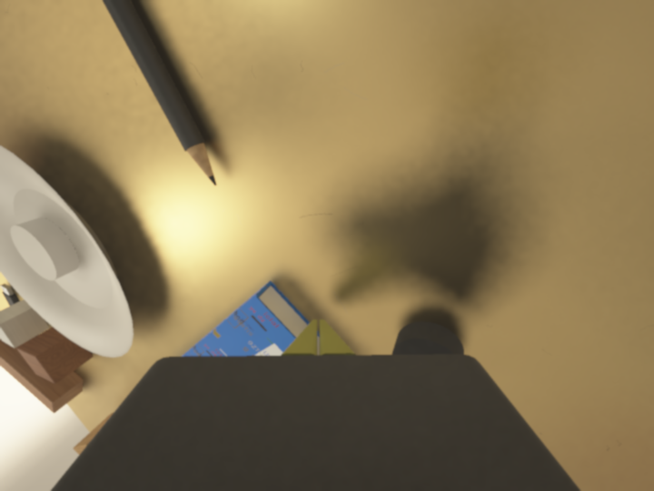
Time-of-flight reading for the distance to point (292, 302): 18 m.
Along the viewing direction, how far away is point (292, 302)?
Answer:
I think there's been a mix-up: it looks like 17.9 centimeters, not 18 m.
